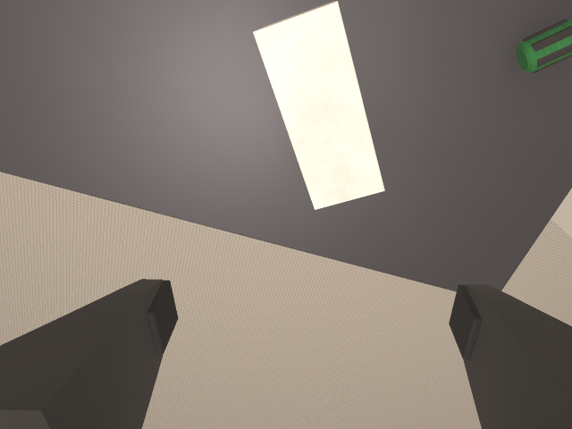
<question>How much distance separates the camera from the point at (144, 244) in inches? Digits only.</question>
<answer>55.7</answer>
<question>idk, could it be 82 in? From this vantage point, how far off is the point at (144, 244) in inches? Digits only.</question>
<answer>55.7</answer>
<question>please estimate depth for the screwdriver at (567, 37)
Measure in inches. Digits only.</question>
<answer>10.4</answer>
